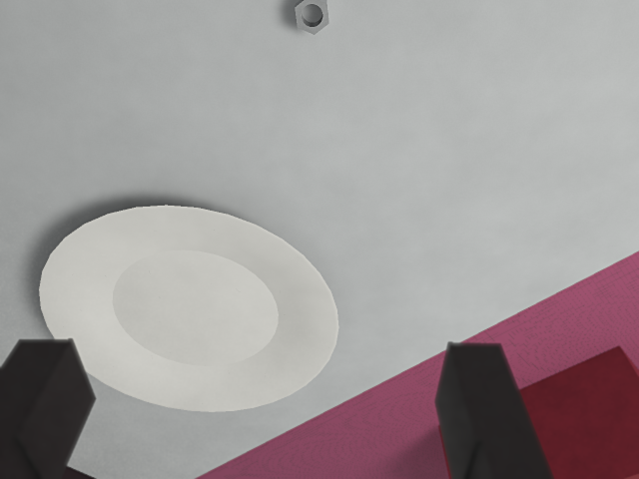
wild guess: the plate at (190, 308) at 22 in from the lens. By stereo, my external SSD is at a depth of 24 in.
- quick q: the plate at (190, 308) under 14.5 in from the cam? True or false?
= false
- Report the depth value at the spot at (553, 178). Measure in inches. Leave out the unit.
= 14.8
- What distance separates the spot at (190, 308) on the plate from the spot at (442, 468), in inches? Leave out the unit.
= 71.8
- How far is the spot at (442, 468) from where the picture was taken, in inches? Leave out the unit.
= 77.2
